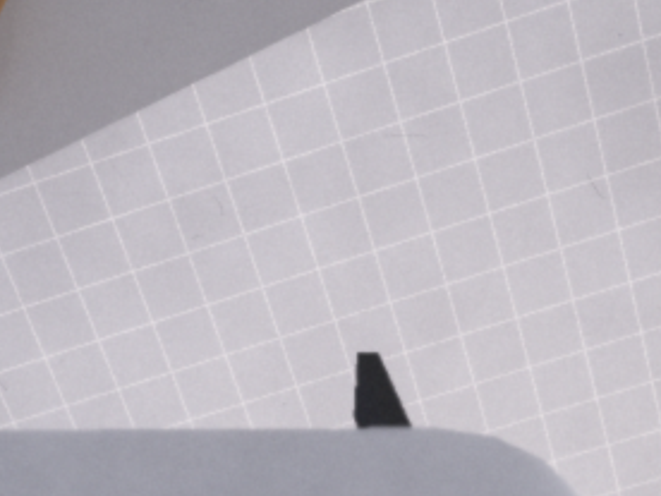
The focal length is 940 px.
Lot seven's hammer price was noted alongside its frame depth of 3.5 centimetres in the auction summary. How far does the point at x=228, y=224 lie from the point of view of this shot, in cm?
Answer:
27.8
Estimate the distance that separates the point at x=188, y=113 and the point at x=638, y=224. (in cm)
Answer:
13.8
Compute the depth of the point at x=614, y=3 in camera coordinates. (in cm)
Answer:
27.5
